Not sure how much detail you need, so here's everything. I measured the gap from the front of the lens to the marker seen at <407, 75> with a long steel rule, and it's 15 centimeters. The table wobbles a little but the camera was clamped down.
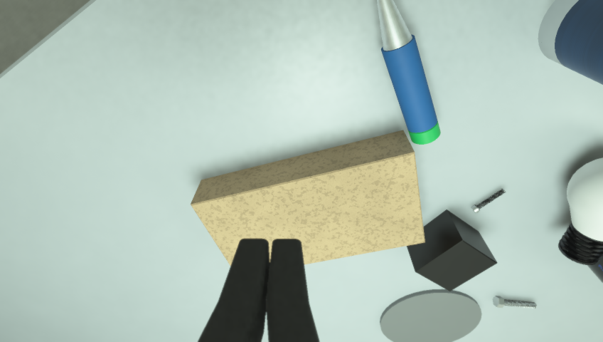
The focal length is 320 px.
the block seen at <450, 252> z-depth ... 20 centimeters
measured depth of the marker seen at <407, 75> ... 15 centimeters
